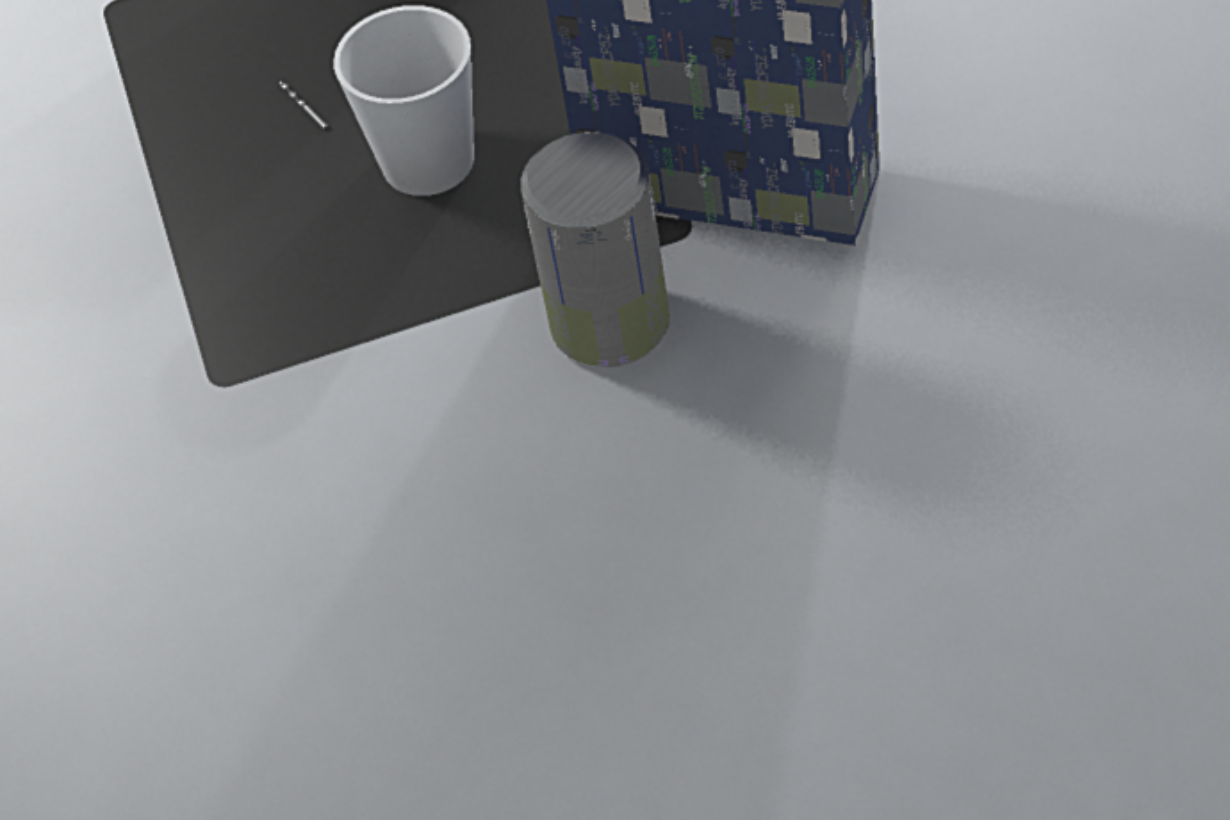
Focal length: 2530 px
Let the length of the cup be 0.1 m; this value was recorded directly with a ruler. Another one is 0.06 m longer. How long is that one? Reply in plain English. That comes to 0.16 m.
